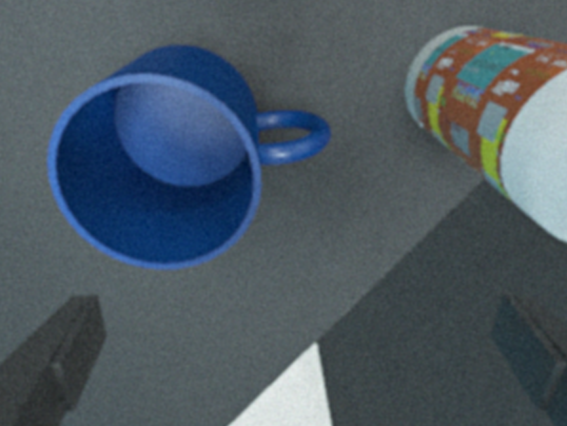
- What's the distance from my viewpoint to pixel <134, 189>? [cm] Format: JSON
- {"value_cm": 25.4}
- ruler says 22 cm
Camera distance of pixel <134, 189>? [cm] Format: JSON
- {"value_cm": 22}
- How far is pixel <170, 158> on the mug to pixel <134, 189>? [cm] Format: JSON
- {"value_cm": 3}
